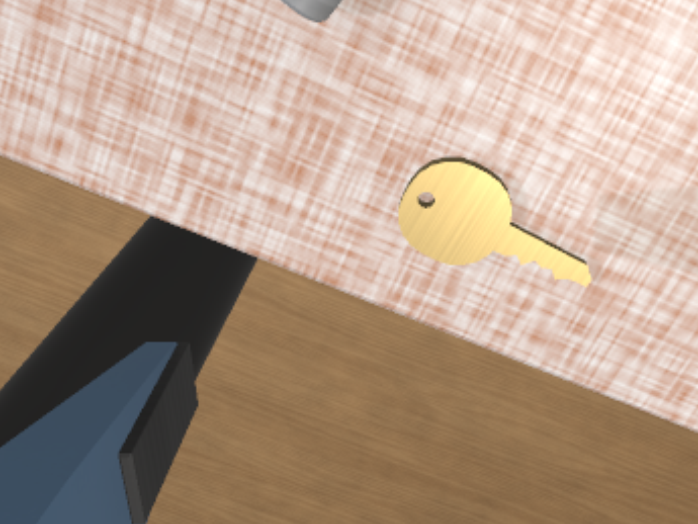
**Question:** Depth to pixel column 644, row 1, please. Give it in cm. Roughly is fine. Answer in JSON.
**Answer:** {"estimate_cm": 16}

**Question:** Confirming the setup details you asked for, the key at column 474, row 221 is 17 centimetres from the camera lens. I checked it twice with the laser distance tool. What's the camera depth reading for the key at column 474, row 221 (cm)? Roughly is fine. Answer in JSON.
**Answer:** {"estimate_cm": 17}

